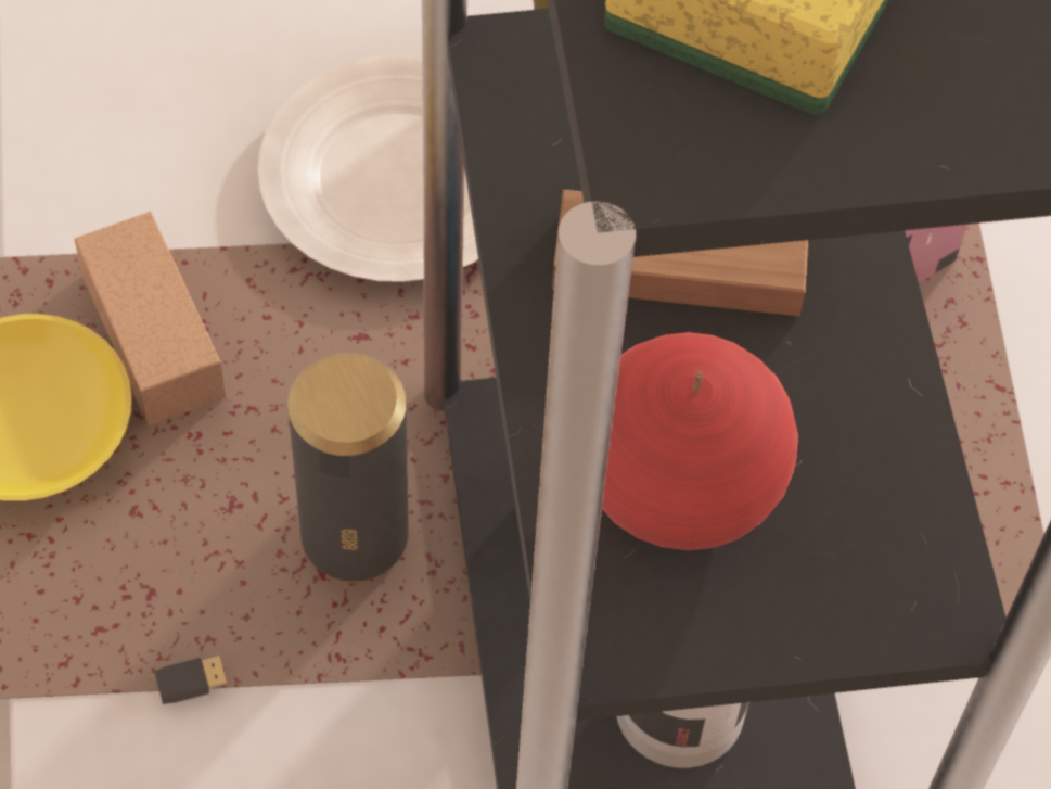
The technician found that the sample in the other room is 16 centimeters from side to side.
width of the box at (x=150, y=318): 4.5 centimeters.
